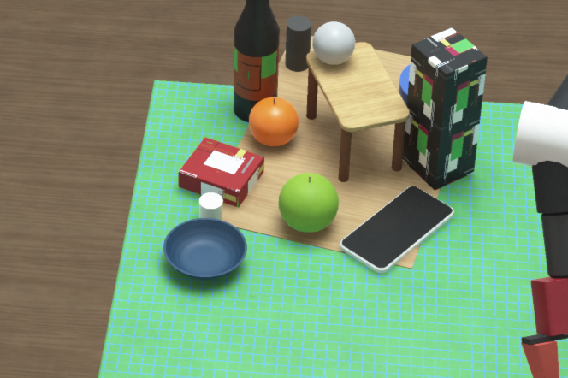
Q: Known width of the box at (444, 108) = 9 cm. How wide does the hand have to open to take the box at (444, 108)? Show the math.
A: Actual size ≈ 9.0 cm (from the question)
Answer: 9.0 cm
